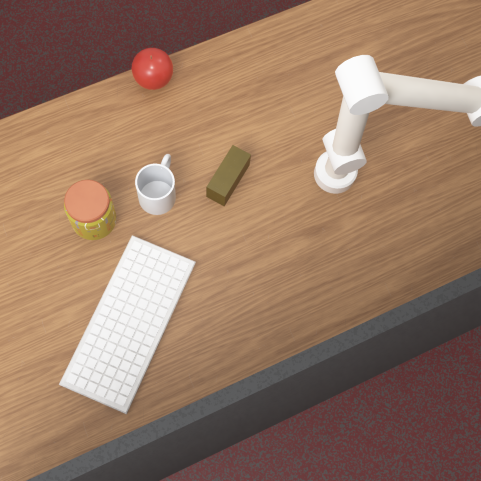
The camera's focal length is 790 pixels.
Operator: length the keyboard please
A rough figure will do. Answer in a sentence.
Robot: The span of the keyboard along its longest direction is 30 centimetres.
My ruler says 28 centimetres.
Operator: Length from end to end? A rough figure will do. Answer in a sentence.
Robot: The span of the keyboard along its longest direction is 28 centimetres.
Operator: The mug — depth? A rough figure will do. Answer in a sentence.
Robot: The z-distance from the camera to the mug is 142 centimetres.
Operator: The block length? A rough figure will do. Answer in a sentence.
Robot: The overall length of the block works out to 10 centimetres.
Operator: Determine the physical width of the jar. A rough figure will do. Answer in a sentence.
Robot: The physical width of the jar comes out to 8 centimetres.
